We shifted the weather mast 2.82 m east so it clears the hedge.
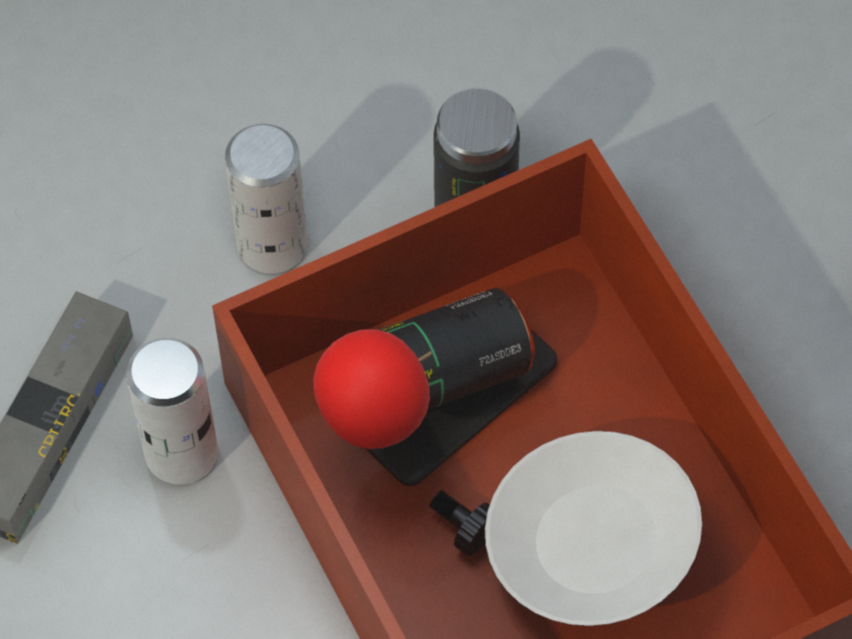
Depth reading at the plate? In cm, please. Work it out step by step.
Physical span ≈ 15.0 cm
Opposite edges: (488, 554), (698, 502)
Span in pixels = sqrt((698 - 488)^2 + (554 - 502)^2) = 216 px
Focal length ≈ 2770 px
Depth = focal length * physical span / span in pixels = 2770 * 15.0 / 216 = 192.4 cm
